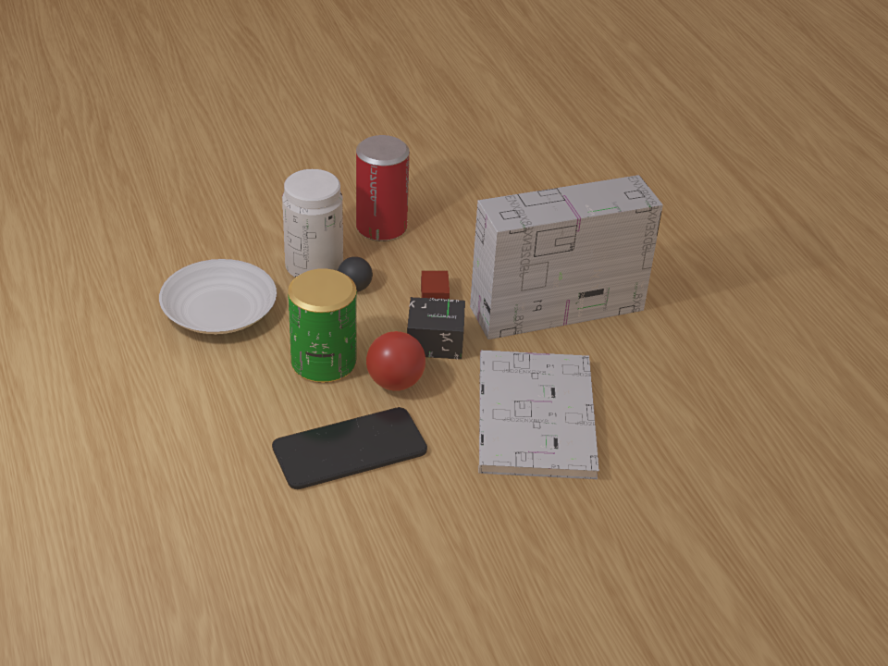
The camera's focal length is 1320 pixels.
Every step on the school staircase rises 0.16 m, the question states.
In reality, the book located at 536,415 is 0.12 m wide.
